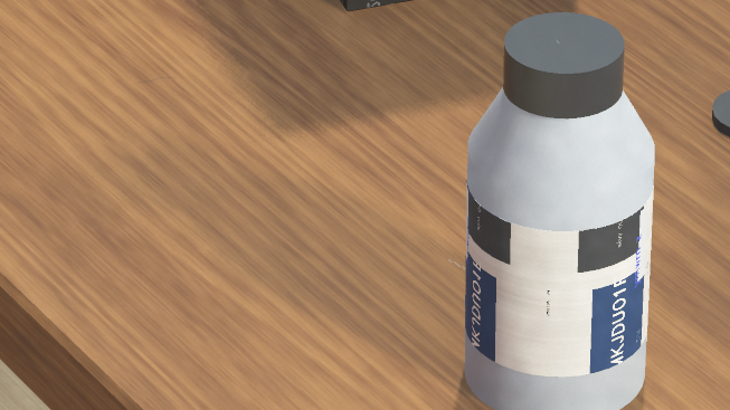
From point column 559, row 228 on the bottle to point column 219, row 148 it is 6.8 inches.
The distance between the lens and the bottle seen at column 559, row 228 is 39.3 inches.
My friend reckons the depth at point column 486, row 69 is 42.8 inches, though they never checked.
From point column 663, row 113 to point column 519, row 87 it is 6.8 inches.
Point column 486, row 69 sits 46.4 inches from the camera.
